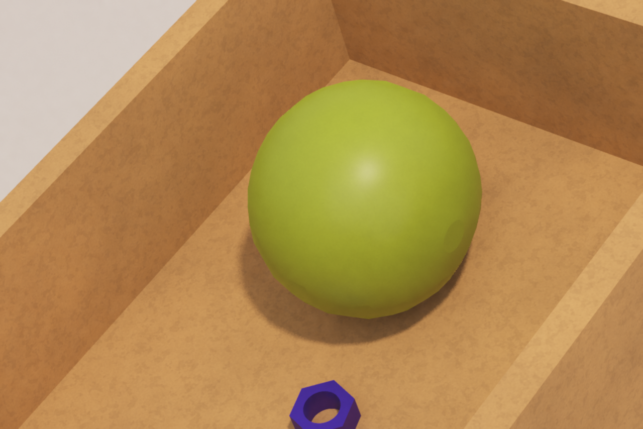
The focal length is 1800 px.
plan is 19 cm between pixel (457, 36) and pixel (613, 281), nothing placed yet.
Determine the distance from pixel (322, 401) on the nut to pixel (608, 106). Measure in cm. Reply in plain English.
From pixel (322, 401) on the nut to pixel (608, 106) it is 14.3 cm.
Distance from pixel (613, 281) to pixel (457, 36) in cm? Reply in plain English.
A string stretched from pixel (457, 36) to pixel (613, 281) would measure 16.2 cm.
